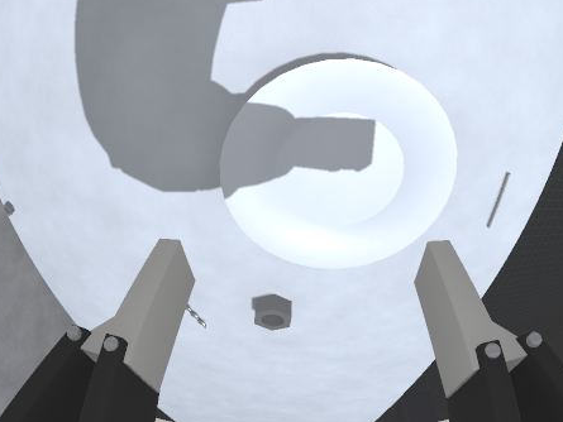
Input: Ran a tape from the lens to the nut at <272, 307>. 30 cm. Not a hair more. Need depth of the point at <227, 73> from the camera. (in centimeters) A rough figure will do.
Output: around 18 cm
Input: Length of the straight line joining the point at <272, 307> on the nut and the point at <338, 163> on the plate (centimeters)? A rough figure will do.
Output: around 17 cm
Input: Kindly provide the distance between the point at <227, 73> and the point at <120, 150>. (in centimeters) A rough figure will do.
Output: around 11 cm
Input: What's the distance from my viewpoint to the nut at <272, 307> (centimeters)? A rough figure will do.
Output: 30 cm
